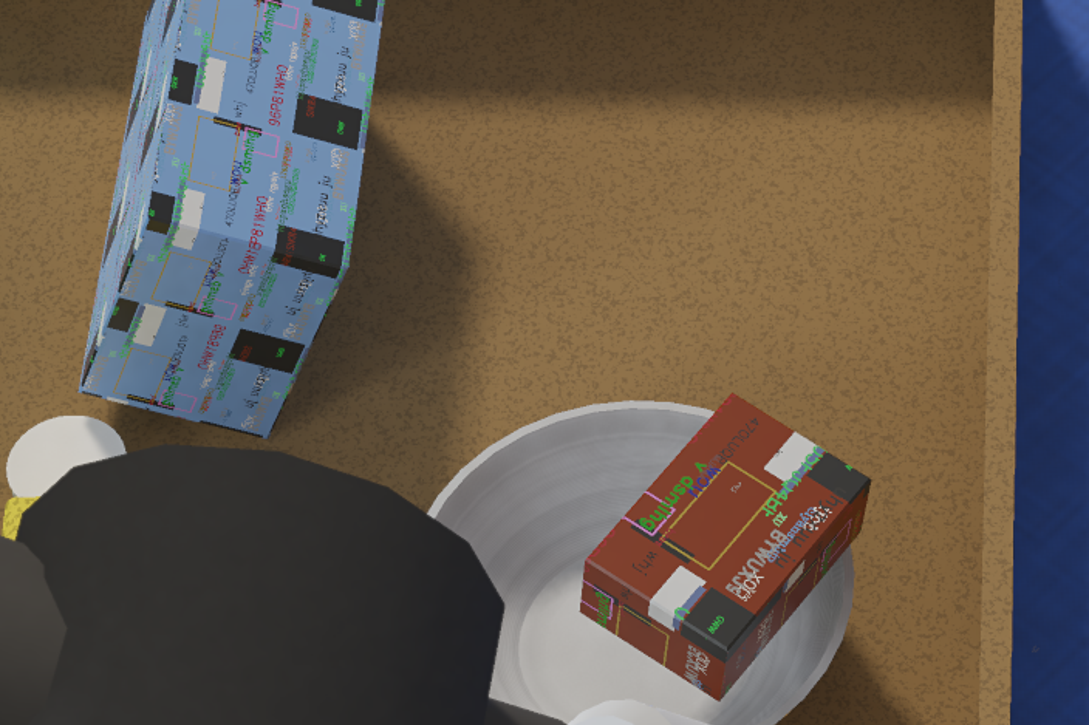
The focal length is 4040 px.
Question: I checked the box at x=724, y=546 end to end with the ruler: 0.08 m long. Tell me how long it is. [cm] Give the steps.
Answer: True span ≈ 8.0 cm, as given
No estimate is needed, so the answer is 8.0 cm.
